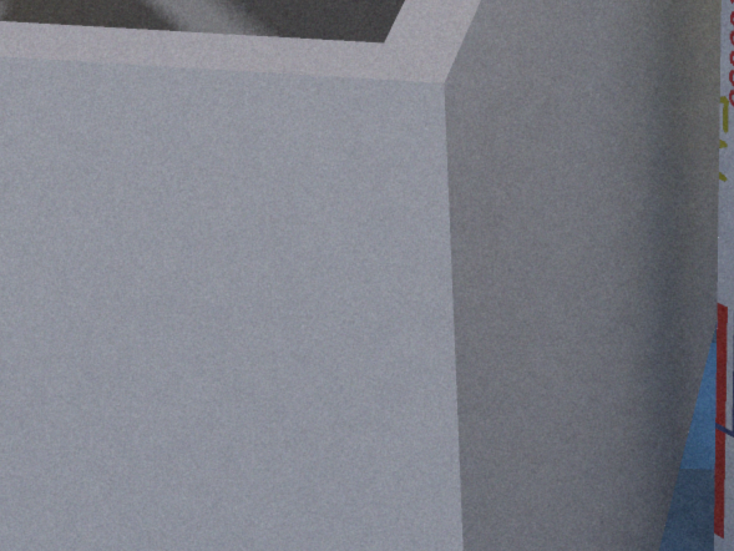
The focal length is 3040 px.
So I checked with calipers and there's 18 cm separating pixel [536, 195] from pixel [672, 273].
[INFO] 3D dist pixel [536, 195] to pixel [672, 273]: 18 cm
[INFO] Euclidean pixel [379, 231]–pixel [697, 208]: 28 cm
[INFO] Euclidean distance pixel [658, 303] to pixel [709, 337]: 10 cm
